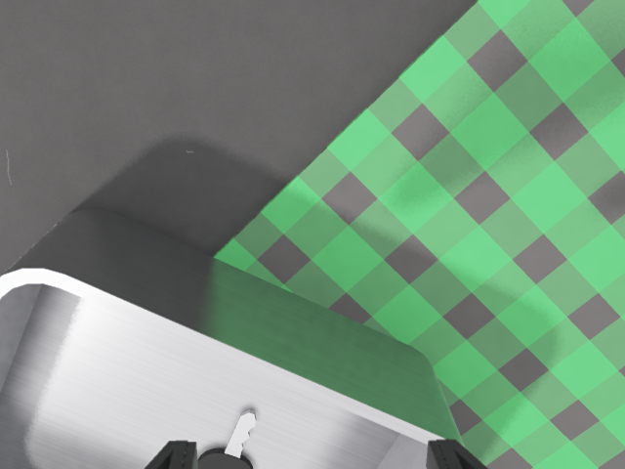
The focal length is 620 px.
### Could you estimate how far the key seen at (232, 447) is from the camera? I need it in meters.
Its depth is about 0.251 m.

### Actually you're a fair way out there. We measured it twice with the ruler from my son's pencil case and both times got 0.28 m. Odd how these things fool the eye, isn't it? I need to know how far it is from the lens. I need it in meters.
The stated value is 0.28 m.

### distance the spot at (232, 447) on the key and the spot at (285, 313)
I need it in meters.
Straight line: 0.081 m.

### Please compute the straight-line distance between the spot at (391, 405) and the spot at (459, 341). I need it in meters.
It comes to 0.068 m.

